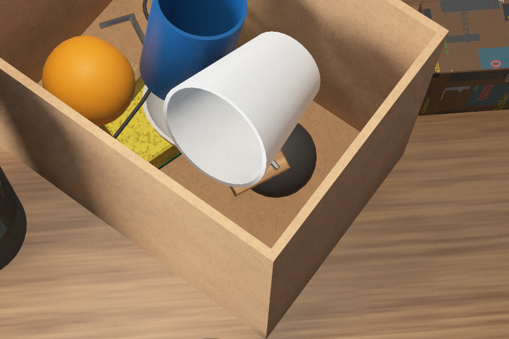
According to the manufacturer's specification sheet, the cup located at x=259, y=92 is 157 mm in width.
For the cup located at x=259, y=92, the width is 157 mm.
